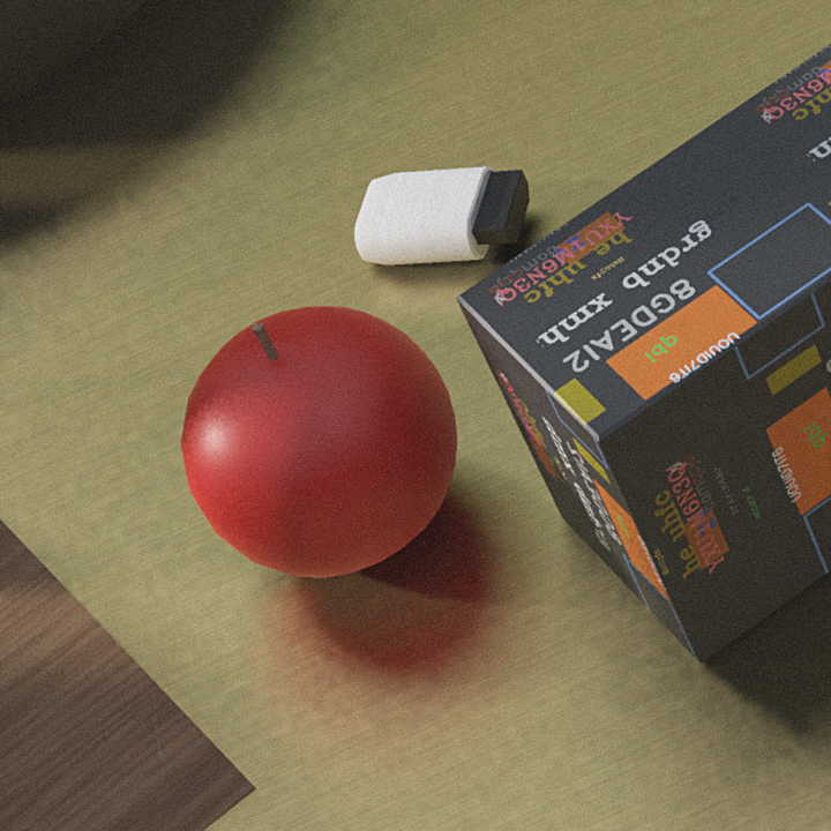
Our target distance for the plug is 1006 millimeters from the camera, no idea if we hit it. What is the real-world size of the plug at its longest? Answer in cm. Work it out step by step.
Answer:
Distance from the camera ~ 87.6 cm
Opposite edges: (357, 221), (525, 210)
Span in the image = sqrt((525 - 357)**2 + (221 - 210)**2) = 168 px
Focal length ~ 3510 px
Actual span = distance from the camera * span in the image / focal length = 87.6 * 168 / 3510 = 4.2 cm
